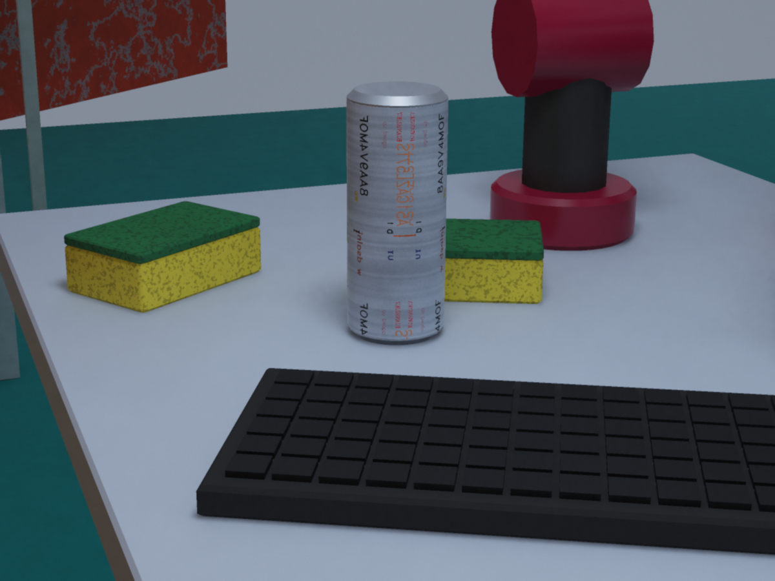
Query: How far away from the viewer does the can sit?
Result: 69.6cm
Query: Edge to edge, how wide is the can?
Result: 5.2cm
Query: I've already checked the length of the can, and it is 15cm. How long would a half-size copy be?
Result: 7.5cm
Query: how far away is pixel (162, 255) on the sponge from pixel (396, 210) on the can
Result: 16.6cm
